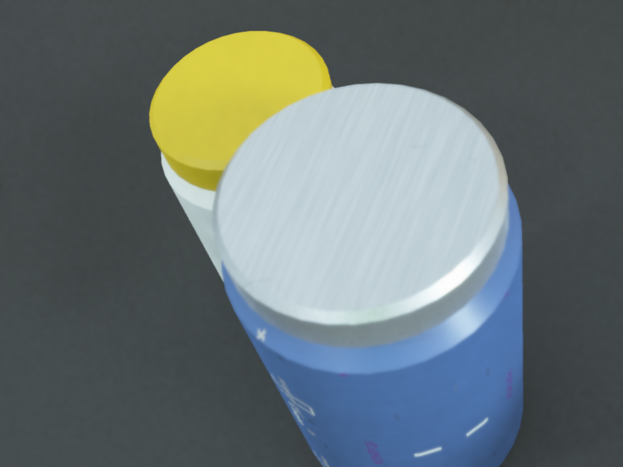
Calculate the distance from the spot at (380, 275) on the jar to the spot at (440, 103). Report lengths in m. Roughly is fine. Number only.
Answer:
0.05
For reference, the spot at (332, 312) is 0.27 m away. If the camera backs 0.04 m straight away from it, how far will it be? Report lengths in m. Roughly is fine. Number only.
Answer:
0.31
